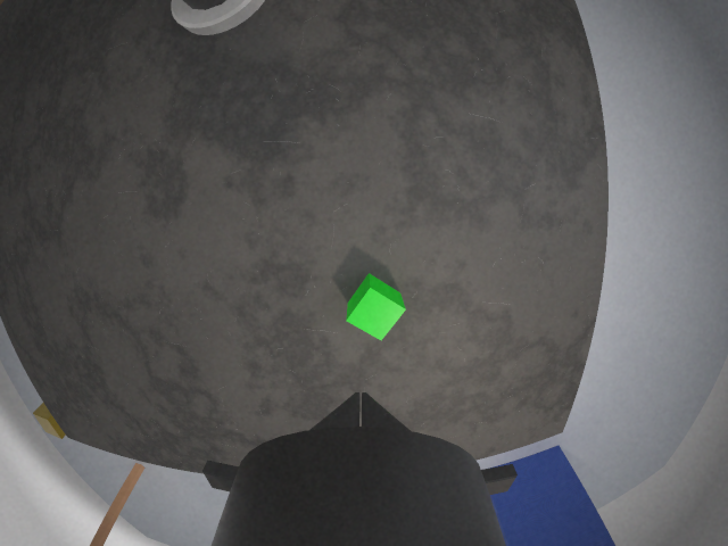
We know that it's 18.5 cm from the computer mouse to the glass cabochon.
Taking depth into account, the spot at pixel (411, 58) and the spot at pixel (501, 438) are 42.9 cm apart.
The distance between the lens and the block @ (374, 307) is 21.8 cm.
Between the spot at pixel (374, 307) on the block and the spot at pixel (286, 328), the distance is 9.1 cm.
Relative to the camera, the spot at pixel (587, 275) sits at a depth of 24.8 cm.
